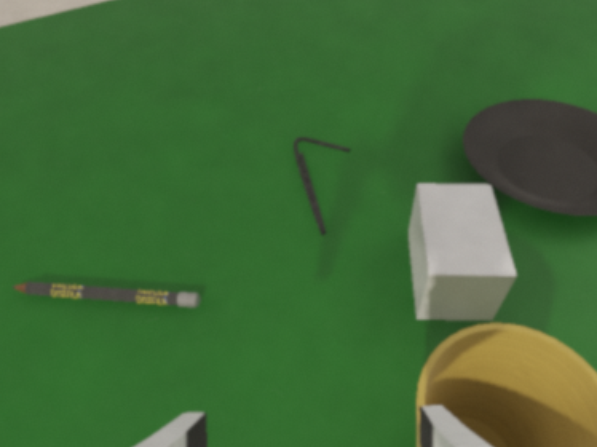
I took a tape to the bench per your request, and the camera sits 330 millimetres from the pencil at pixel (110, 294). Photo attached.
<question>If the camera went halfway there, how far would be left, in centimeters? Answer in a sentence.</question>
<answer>It works out to 16.5 centimetres.</answer>
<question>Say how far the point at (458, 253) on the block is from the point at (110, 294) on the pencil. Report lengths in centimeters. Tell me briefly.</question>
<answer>Straight line: 25.7 centimetres.</answer>
